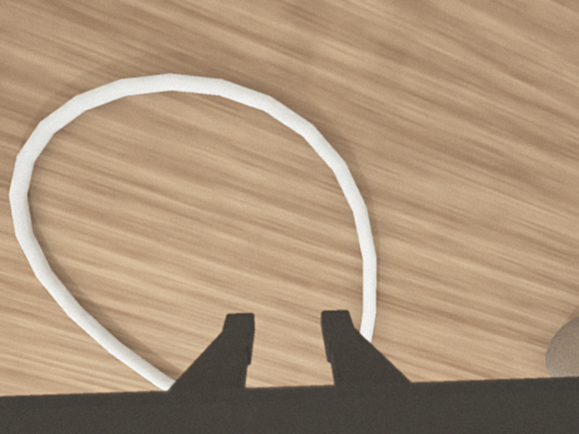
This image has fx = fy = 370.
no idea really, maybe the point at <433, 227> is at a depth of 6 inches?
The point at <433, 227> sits 6.6 inches from the camera.
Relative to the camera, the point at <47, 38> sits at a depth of 5.5 inches.
